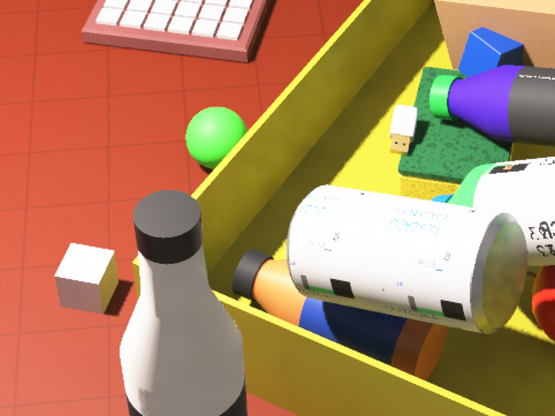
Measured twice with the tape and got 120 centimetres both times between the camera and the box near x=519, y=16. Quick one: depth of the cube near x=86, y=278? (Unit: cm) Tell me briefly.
111.3 centimetres.
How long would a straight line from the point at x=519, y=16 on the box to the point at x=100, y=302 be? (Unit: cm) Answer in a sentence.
I get 42.5 centimetres.
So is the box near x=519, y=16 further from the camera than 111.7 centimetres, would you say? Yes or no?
Yes.
